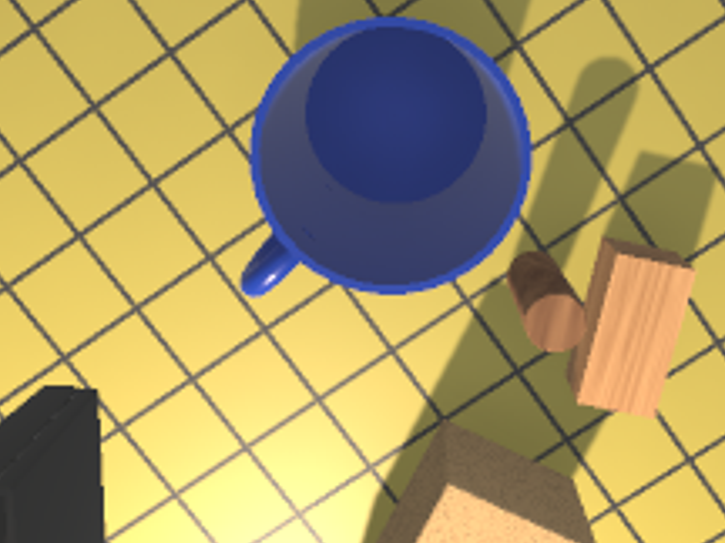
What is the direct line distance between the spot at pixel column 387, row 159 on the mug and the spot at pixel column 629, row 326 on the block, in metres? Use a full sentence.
From the spot at pixel column 387, row 159 on the mug to the spot at pixel column 629, row 326 on the block it is 0.129 metres.

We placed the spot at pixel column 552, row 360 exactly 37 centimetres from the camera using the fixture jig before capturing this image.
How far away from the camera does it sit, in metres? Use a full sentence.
The spot at pixel column 552, row 360 has a depth from the camera of 0.37 metres.

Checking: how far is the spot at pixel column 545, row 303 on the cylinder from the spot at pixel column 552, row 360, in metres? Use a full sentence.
Measured point to point, the spot at pixel column 545, row 303 on the cylinder and the spot at pixel column 552, row 360 are 0.076 metres apart.

